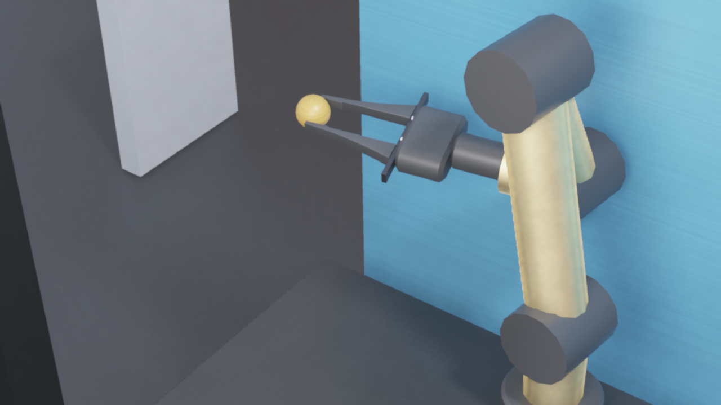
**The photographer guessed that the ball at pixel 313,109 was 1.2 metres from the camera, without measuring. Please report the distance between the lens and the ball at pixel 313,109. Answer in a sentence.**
Its depth is about 1.5 metres.

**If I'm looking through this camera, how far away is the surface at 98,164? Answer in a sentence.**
That's 3.4 metres.

